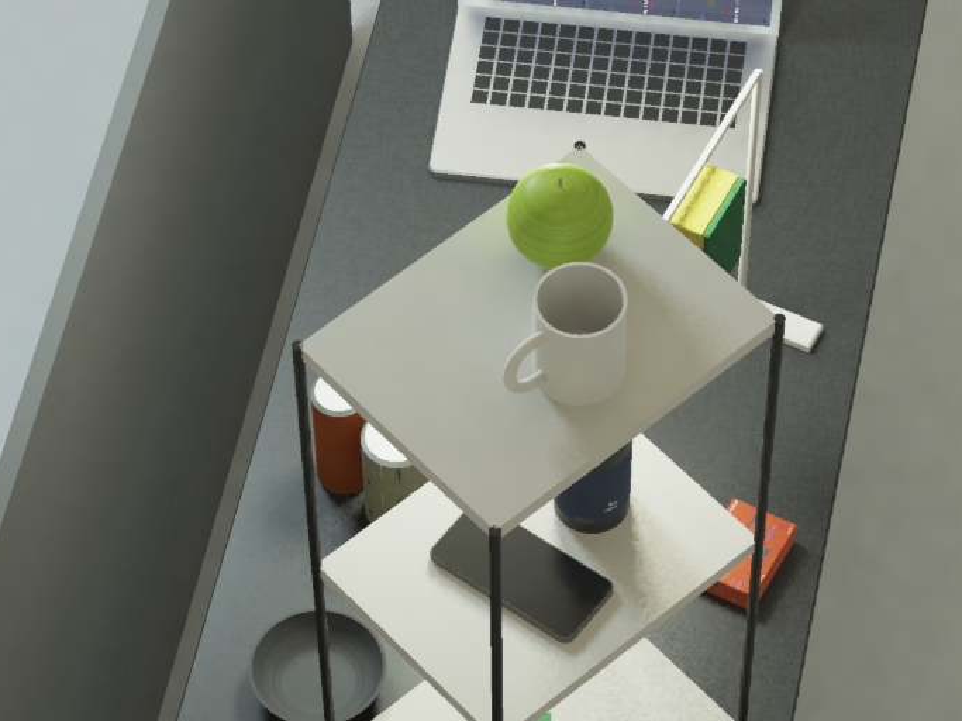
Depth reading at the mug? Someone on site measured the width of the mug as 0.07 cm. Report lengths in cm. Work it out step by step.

0.07 cm can't be right, so I'll go by the picture.
Real span: about 7.0 cm
Edge pixels: (533, 324), (625, 343)
Span in the image = sqrt((625 - 533)^2 + (343 - 324)^2) = 94 px
Focal length: about 3850 px
Distance = focal length * real span / span in the image = 3850 * 7.0 / 94 = 286.7 cm
